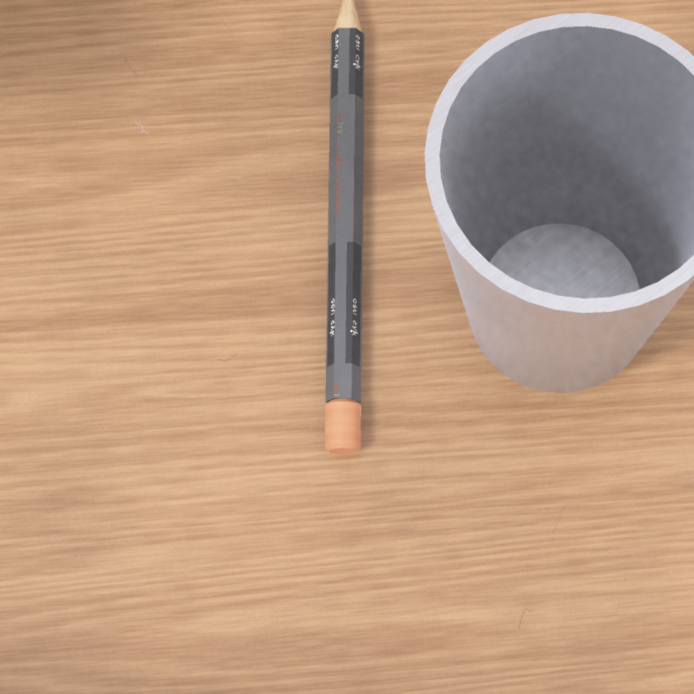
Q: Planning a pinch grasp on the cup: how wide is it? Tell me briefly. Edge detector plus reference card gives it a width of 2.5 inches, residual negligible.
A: 2.5 inches
